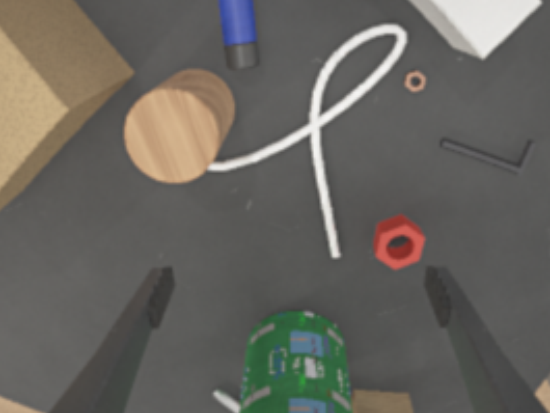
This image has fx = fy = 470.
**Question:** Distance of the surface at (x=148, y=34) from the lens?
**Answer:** It's about 0.225 metres away.

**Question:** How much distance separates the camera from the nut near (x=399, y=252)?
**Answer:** Roughly 0.269 metres.

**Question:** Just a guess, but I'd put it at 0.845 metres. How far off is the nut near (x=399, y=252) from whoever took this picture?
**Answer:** About 0.269 metres.

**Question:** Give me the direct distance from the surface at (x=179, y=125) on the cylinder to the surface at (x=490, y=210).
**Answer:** It comes to 0.186 metres.

